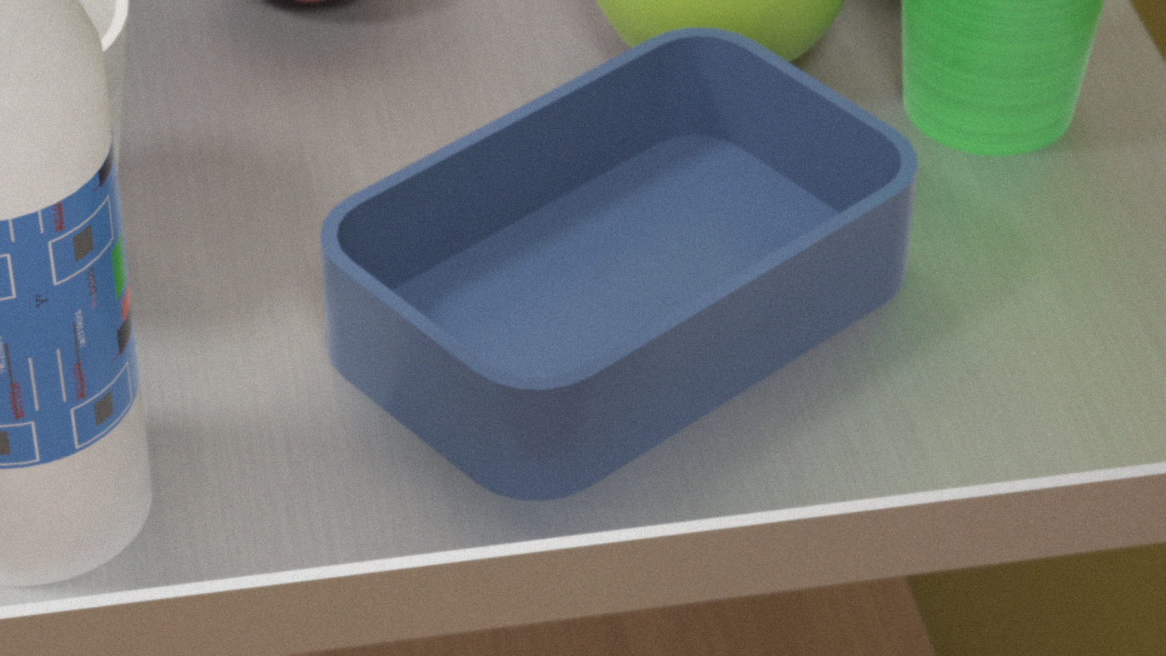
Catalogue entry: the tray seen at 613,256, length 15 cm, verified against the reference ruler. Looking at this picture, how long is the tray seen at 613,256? 15 cm
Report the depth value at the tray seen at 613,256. 76.9 cm
